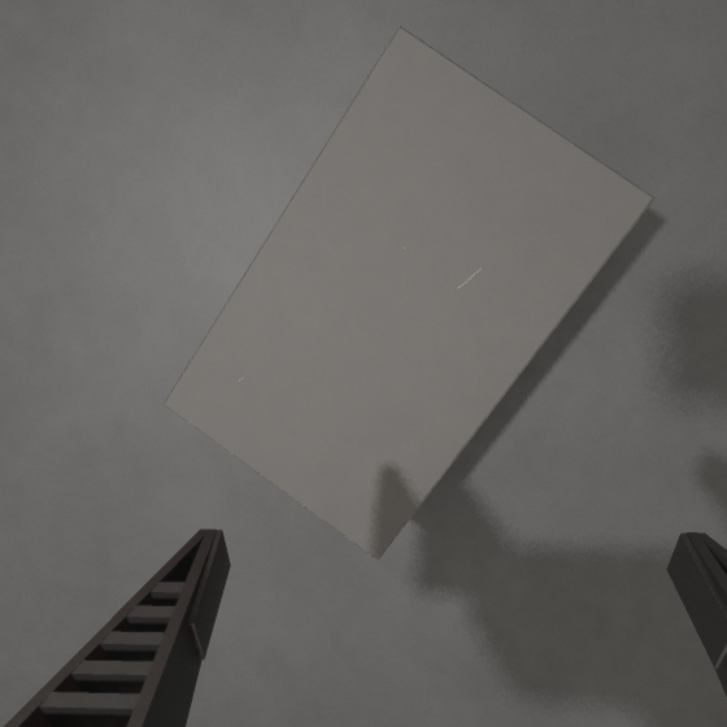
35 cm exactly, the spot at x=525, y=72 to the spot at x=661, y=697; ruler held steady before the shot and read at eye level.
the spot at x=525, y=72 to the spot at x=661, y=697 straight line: 35 cm
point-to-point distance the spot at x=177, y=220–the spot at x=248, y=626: 25 cm
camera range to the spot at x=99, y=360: 35 cm
